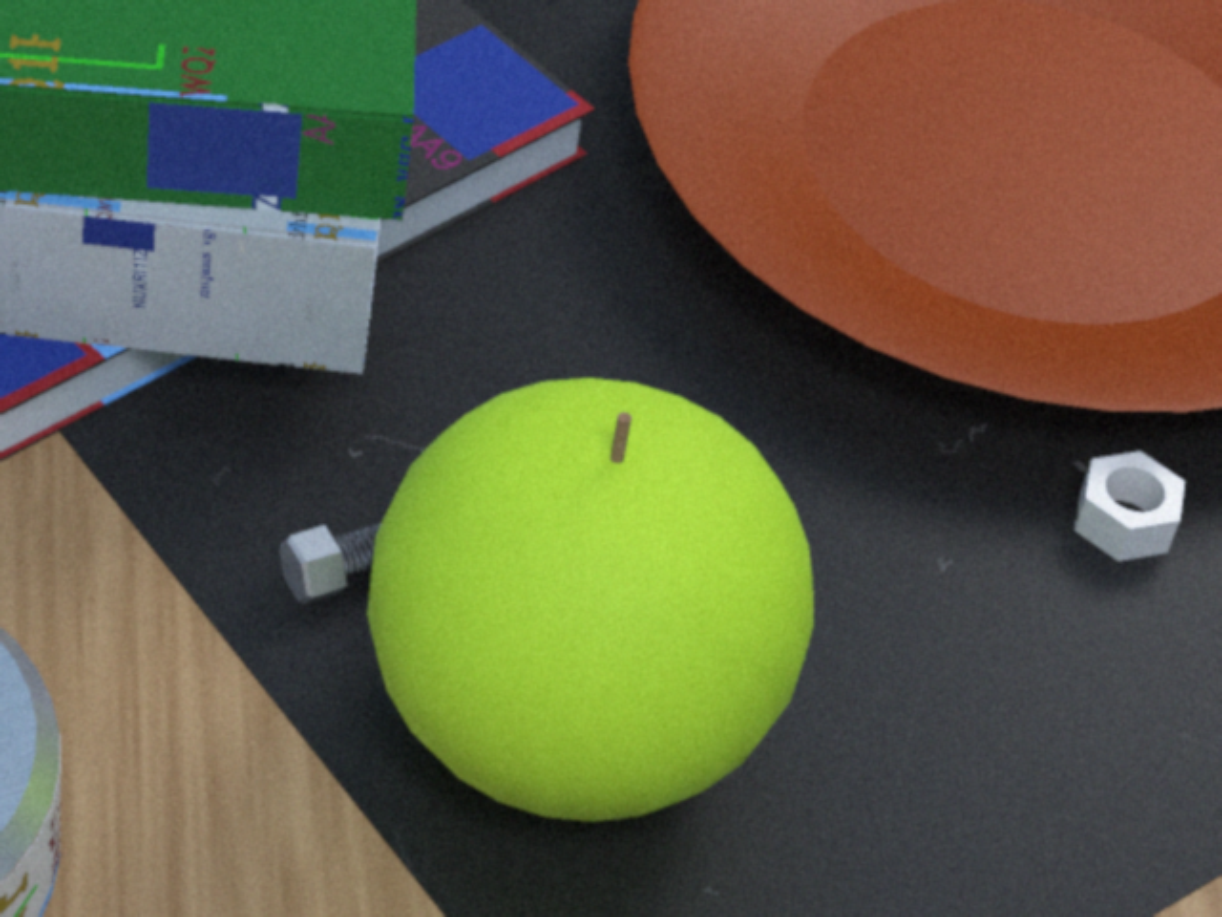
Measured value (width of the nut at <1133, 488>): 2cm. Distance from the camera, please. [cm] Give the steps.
Actual span = 2.0 cm (your figure)
Edges: (1081, 498), (1179, 514)
Span in pixels = √((1179 − 1081)² + (514 − 498)²) = 99 px
Focal length ≈ 3260 px
Distance from the camera = focal length × actual span ÷ span in pixels = 3260 × 2.0 ÷ 99 = 65.9 cm
